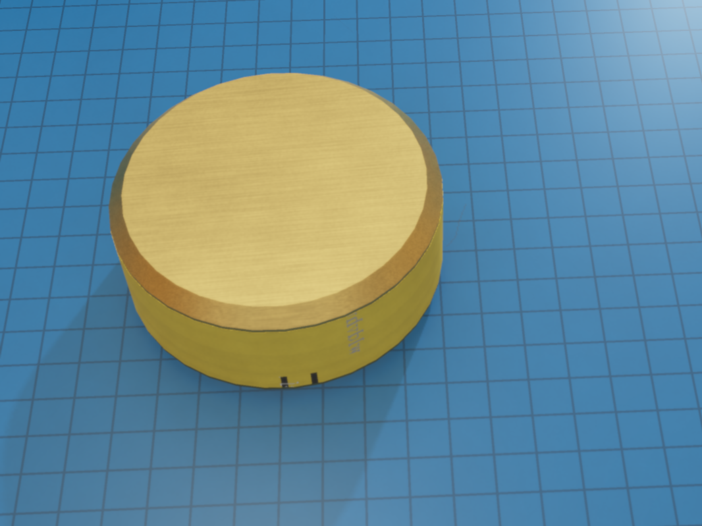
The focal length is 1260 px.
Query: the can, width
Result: 8.2 centimetres
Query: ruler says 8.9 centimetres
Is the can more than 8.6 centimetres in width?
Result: yes
